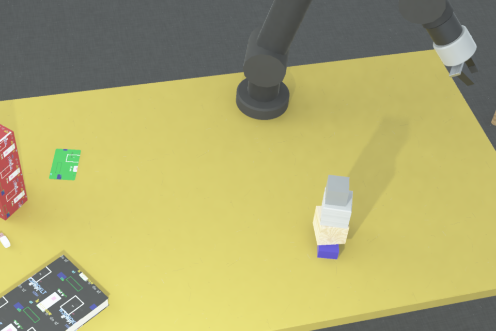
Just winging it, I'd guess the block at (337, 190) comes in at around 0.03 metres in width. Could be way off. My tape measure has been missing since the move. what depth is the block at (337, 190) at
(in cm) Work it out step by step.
Physical span ≈ 4.4 cm
Opposite edges: (325, 189), (349, 192)
Span in pixels = √((349 − 325)² + (192 − 189)²) = 24 px
Focal length ≈ 830 px
Distance from the camera = focal length × physical span ÷ span in pixels = 830 × 4.4 ÷ 24 = 152.2 cm
